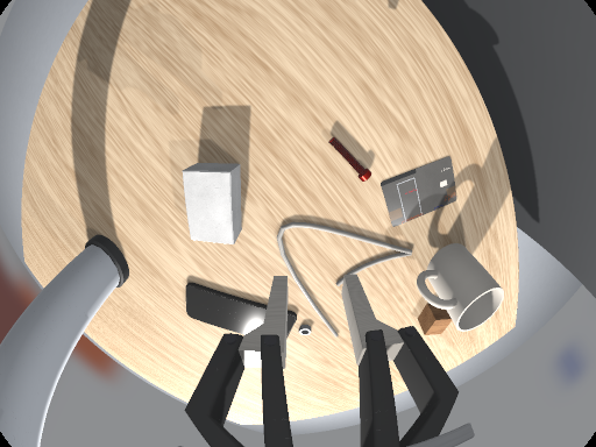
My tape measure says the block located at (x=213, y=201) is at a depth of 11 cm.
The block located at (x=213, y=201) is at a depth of 11 cm.
